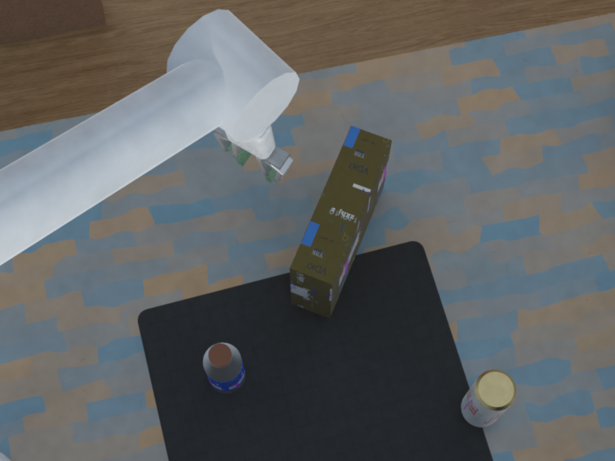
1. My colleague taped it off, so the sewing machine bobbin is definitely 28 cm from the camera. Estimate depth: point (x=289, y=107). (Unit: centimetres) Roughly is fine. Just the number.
162
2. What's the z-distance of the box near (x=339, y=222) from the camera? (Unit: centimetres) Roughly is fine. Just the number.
137
